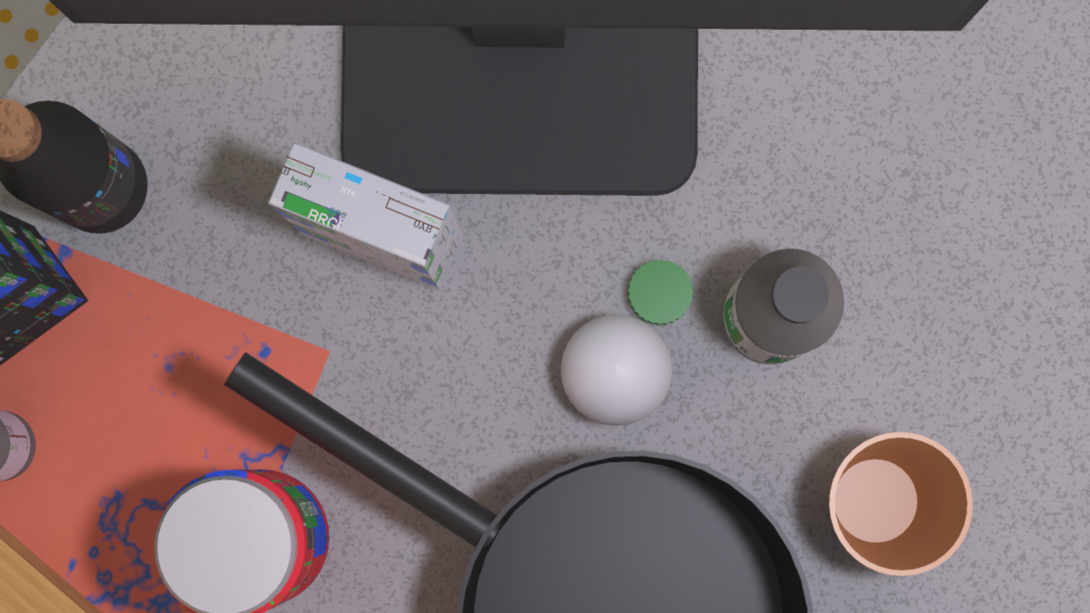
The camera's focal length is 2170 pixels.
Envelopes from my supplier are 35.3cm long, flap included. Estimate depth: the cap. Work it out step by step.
Physical size ≈ 3.9 cm
Endpoints: (637, 270), (682, 315)
Size in the image = √((682 - 637)² + (315 - 270)²) = 64 px
Distance from the camera = focal length × physical size / size in the image = 2170 × 3.9 / 64 = 132.2 cm
